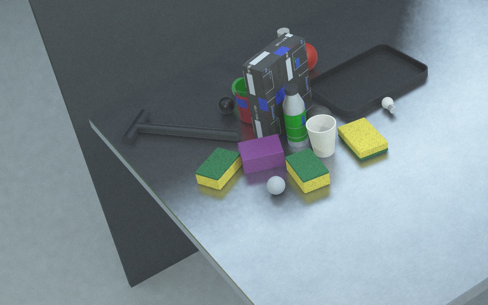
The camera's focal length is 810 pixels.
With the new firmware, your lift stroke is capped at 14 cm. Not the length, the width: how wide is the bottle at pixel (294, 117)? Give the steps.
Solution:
Depth: about 181.9 cm
Edges: (284, 116), (305, 113)
Size in pixels = sqrt((305 - 284)^2 + (116 - 113)^2) = 21 px
Physical size = depth * size in pixels / focal length = 181.9 * 21 / 810 = 4.7 cm
